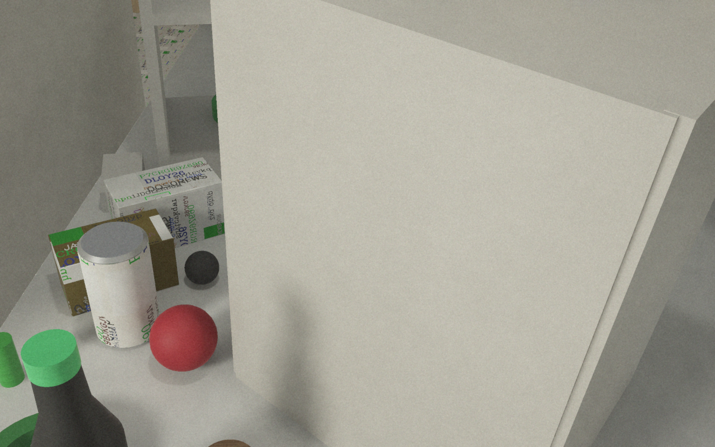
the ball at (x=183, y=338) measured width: 6 cm.
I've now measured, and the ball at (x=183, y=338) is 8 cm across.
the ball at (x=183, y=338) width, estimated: 8 cm.
